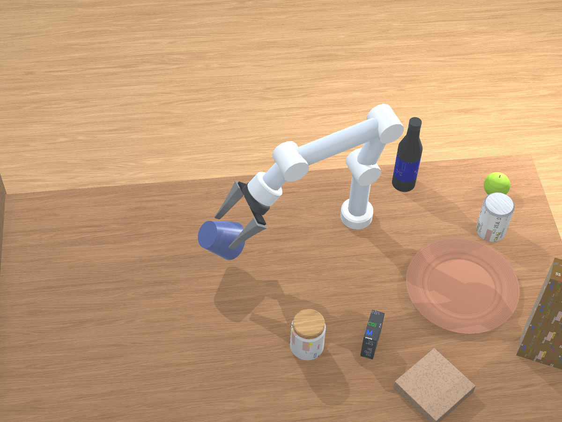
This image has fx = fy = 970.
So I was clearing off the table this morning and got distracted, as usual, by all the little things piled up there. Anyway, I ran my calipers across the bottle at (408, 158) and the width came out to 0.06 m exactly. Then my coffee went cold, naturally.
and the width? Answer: 0.06 m
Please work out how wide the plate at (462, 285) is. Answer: Approx. 0.27 m
